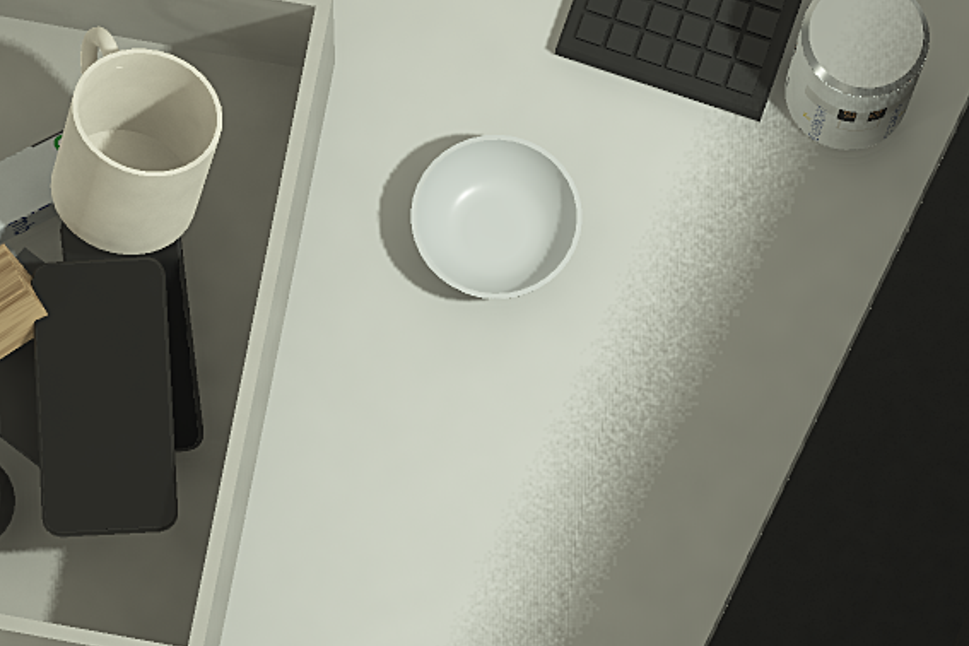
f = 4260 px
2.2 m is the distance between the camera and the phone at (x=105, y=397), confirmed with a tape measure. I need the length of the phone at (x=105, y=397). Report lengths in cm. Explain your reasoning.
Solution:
Distance ≈ 220.0 cm, as given
Edges: (96, 259), (111, 534)
Apparent size = √((111 − 96)² + (534 − 259)²) = 275 px
Physical size = distance × apparent size ÷ focal length = 220.0 × 275 ÷ 4260 = 14.2 cm
